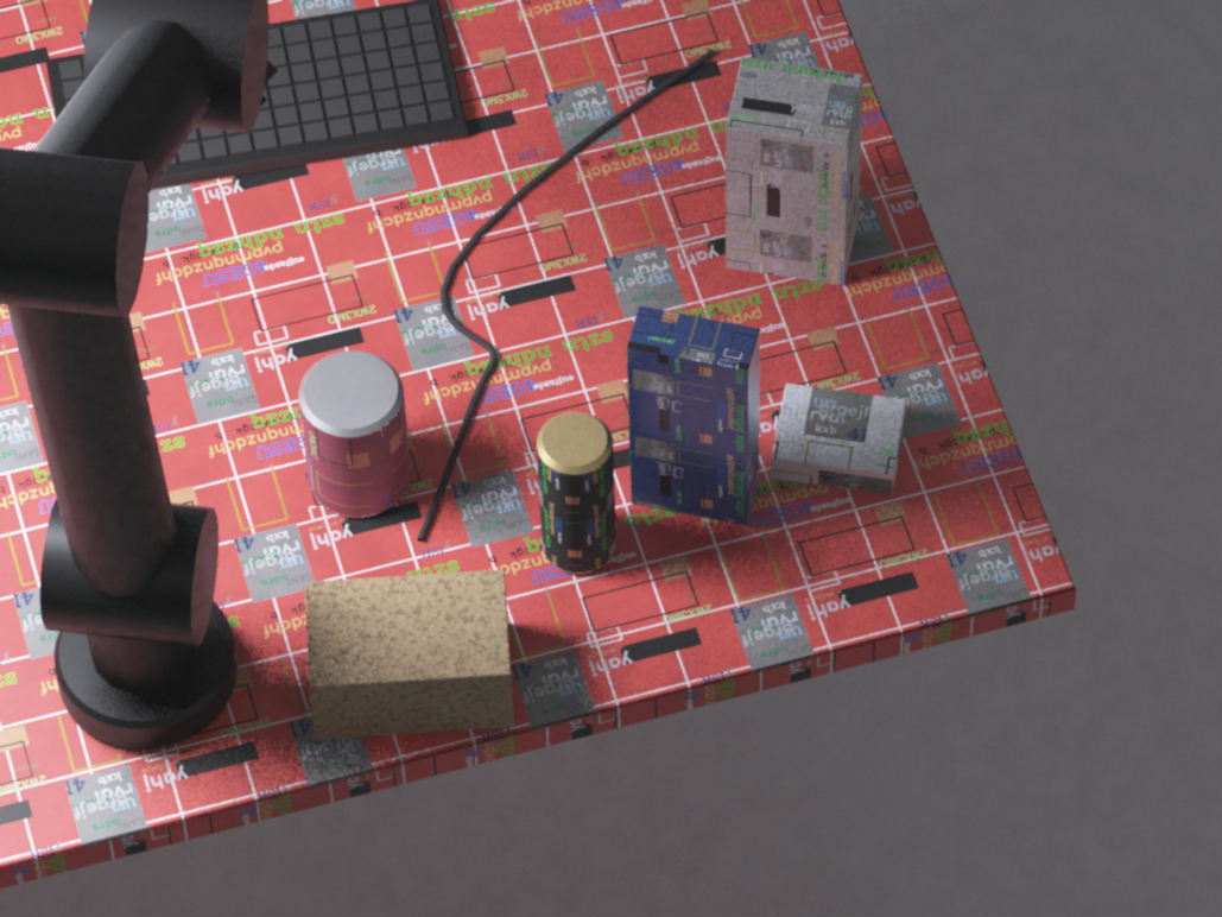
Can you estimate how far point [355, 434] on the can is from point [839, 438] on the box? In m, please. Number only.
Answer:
0.35
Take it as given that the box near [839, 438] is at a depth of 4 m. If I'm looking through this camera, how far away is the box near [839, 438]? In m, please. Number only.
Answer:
4
